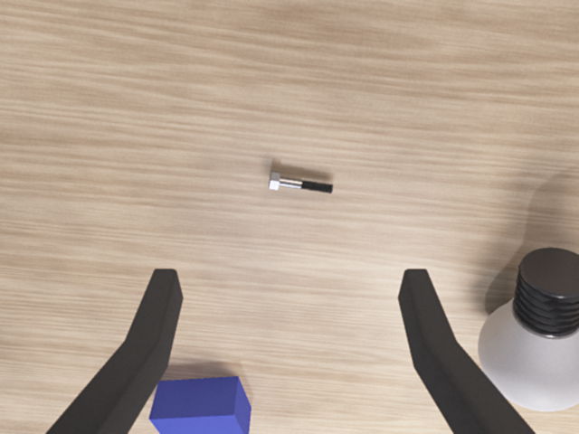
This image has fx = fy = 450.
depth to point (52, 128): 6 inches.
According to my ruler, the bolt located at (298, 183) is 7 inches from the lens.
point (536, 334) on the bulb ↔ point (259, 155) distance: 5 inches.
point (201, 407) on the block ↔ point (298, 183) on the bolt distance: 7 inches.
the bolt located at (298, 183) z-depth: 7 inches.
